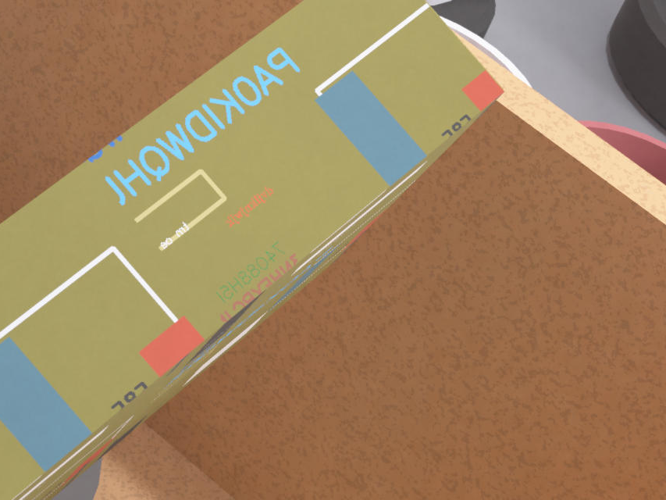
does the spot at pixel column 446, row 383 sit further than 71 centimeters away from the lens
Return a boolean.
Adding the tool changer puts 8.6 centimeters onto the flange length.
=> false
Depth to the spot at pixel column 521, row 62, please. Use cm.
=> In camera coordinates, the spot at pixel column 521, row 62 has a depth of 79.1 centimeters.
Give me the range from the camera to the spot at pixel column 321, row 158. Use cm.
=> The distance between the lens and the spot at pixel column 321, row 158 is 34.7 centimeters.
